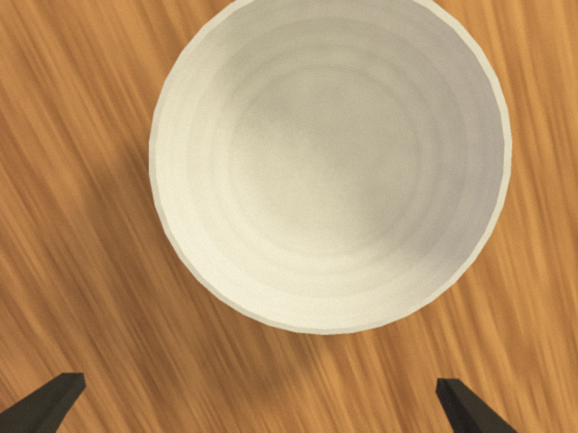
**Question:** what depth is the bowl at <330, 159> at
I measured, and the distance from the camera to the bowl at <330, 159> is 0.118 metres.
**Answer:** 0.118 metres

